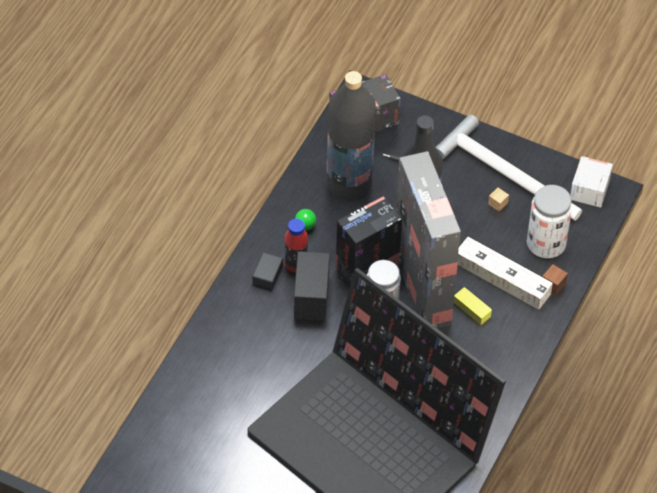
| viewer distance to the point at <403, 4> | 610 centimetres. |
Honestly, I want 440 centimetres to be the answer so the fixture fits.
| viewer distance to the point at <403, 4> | 610 centimetres. |
